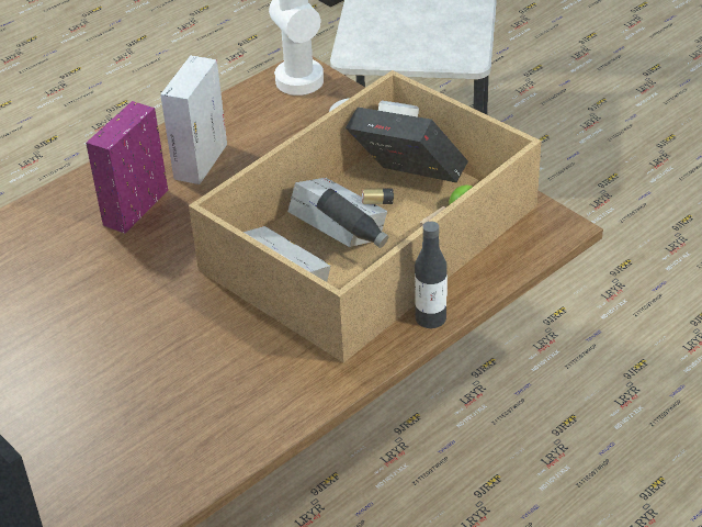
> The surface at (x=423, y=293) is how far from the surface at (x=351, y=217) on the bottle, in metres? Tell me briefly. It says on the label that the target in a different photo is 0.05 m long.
Looks like 0.22 m.
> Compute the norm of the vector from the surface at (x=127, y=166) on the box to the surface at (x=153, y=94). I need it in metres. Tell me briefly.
About 1.73 m, straight-line.
